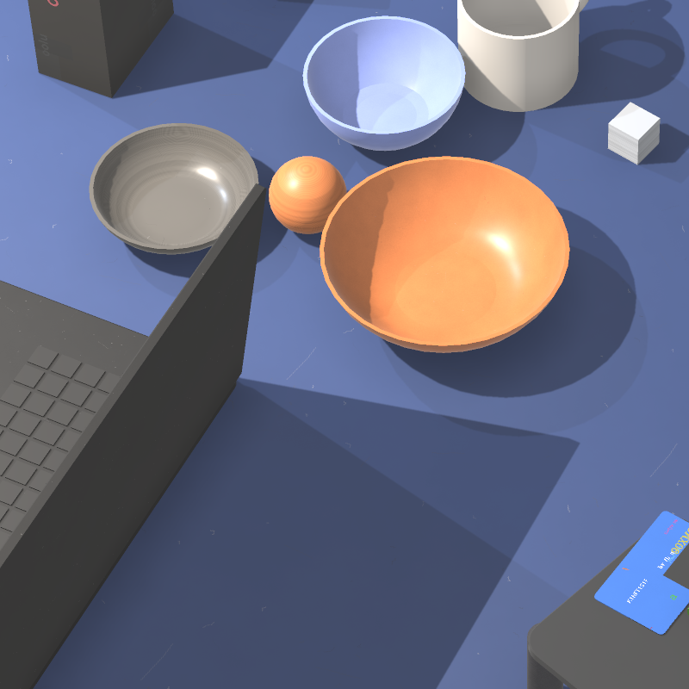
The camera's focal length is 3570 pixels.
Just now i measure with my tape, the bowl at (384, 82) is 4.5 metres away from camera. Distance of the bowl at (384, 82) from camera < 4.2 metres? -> nope
